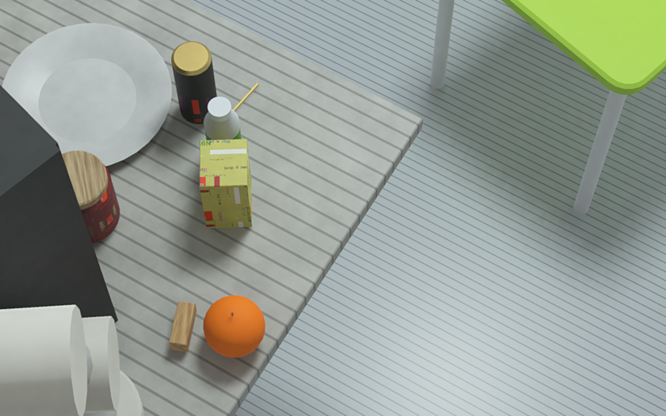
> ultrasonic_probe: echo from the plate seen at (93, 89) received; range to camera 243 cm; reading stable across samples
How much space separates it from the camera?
243 cm
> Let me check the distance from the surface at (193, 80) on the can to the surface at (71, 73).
27 cm
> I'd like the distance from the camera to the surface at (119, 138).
238 cm
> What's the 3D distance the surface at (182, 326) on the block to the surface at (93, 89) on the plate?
47 cm
